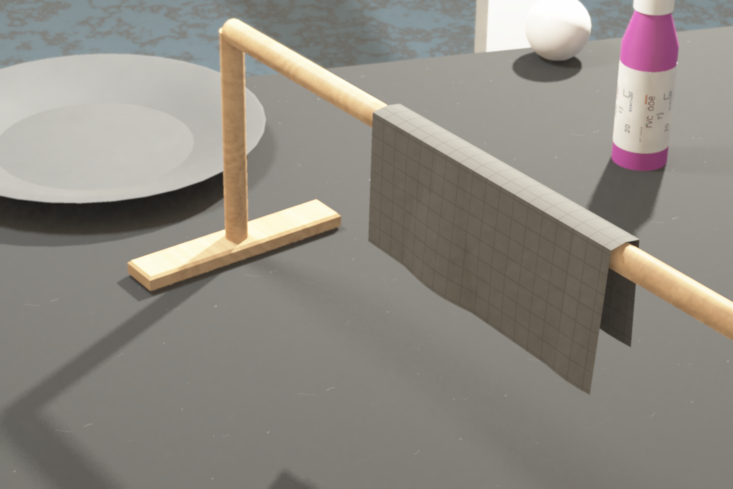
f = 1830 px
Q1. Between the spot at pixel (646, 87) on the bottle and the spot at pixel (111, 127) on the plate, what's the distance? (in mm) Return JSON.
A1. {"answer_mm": 423}

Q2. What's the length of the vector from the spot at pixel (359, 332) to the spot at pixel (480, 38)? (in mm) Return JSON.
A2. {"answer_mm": 1639}

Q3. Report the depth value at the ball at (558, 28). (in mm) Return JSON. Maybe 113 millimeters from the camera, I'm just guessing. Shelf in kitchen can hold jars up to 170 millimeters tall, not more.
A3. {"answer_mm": 1566}

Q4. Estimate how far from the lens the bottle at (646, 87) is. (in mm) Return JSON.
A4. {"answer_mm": 1384}

